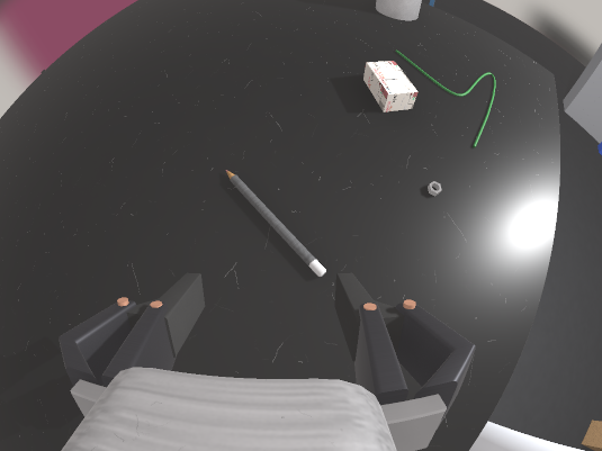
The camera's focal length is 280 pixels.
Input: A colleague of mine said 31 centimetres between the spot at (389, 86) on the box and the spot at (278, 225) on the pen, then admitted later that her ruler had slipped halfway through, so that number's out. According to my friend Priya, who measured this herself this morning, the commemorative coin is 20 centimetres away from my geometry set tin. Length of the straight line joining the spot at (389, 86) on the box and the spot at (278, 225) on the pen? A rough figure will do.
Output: Approx. 21 centimetres
